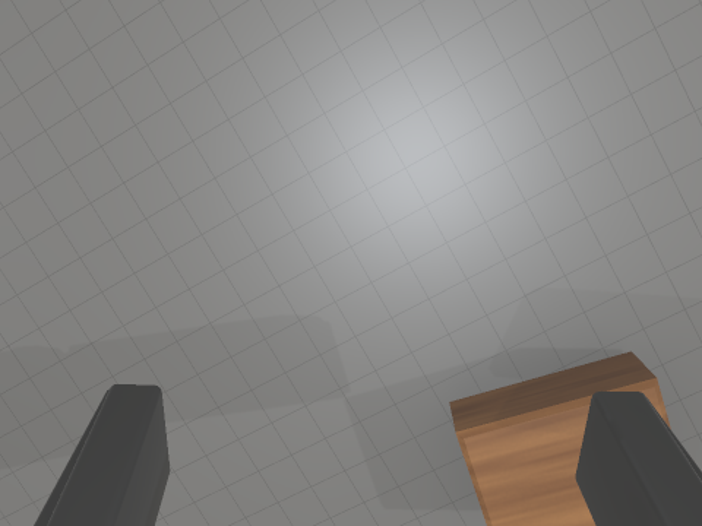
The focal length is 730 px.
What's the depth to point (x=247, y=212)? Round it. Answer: ~18 centimetres
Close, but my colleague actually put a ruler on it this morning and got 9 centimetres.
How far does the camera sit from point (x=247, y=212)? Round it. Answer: 9 centimetres
